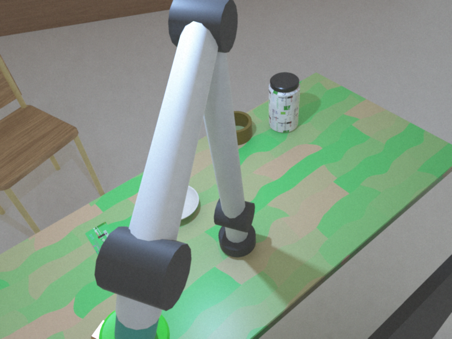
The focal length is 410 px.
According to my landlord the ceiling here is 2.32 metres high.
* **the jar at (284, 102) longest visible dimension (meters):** 0.16
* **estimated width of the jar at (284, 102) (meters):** 0.08
